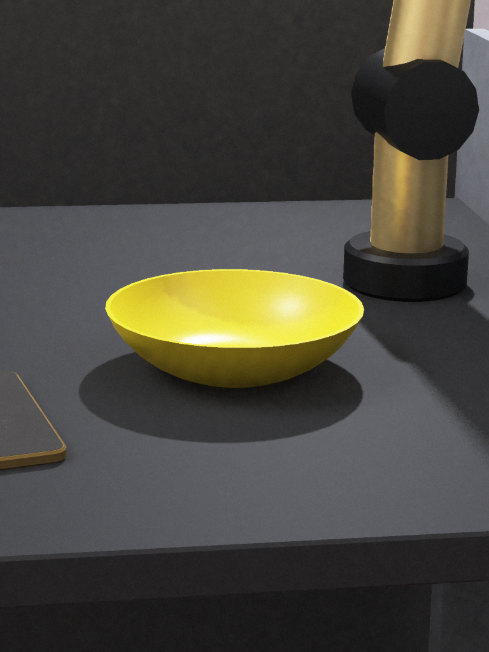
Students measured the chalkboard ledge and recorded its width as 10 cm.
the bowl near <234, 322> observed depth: 113.5 cm
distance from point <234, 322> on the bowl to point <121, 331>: 13 cm
